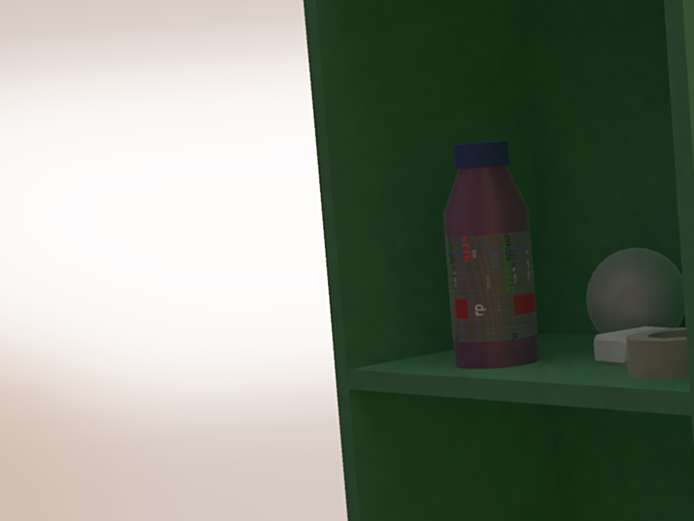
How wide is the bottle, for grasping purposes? 4.6 cm.
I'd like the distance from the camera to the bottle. 107.6 cm.
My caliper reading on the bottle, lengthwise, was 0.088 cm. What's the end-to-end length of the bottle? That 0.088 cm doesn't fit this picture. I'd estimate 12.3 cm.
